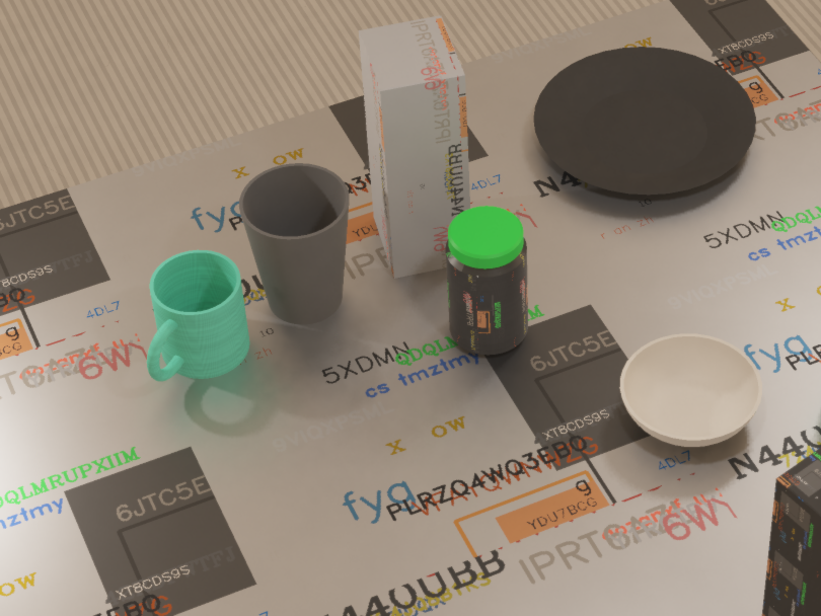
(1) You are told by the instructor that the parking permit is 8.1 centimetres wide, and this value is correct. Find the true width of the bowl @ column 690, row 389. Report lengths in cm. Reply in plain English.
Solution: Approximately 11 centimetres.
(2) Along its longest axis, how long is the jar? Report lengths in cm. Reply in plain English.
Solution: It measures roughly 12 centimetres.
